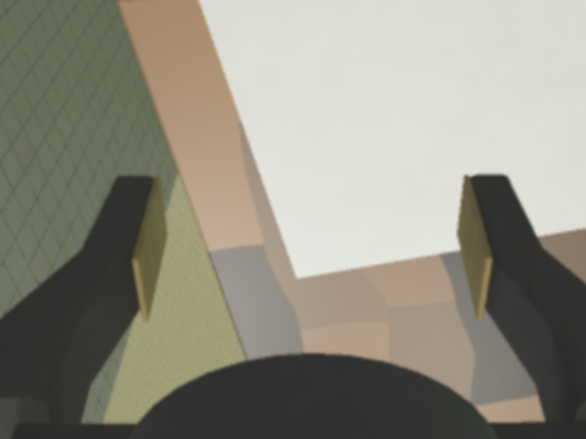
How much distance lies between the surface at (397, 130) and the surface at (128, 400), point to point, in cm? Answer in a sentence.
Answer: Between the surface at (397, 130) and the surface at (128, 400), the distance is 157.5 centimeters.
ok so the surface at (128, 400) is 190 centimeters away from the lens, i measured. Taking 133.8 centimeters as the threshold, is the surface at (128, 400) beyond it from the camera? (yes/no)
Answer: yes
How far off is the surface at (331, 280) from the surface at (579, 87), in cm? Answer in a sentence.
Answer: The surface at (579, 87) and the surface at (331, 280) are 19.2 centimeters apart.
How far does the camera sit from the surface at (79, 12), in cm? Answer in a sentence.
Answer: Relative to the camera, the surface at (79, 12) sits at a depth of 112.8 centimeters.
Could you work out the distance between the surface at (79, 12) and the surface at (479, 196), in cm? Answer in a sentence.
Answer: The surface at (79, 12) and the surface at (479, 196) are 106.4 centimeters apart.
